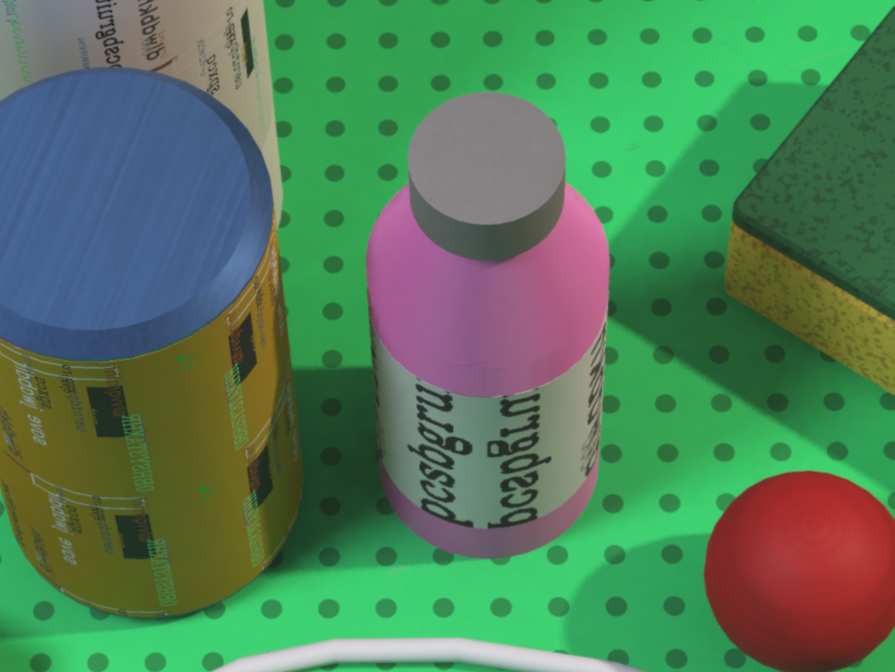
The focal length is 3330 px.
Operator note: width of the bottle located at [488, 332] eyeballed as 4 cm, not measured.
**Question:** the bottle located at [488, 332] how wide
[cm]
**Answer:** 4.7 centimeters

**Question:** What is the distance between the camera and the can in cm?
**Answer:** 62 centimeters

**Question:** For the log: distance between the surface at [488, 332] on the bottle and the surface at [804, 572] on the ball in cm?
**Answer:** 8.7 centimeters

